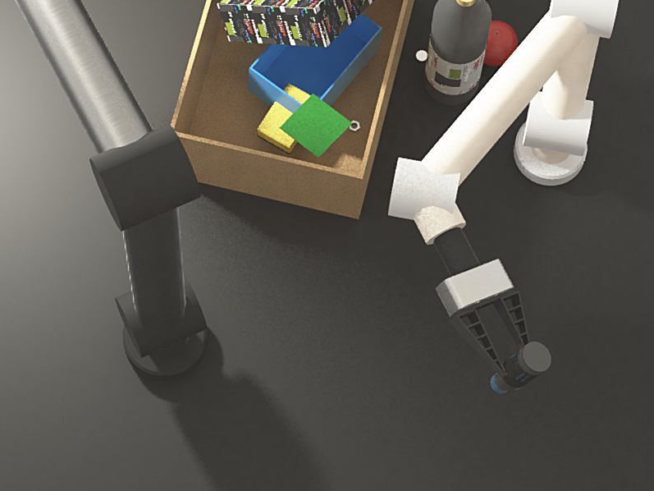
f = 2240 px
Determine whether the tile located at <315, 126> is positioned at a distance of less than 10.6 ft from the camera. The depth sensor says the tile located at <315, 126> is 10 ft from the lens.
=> Yes.
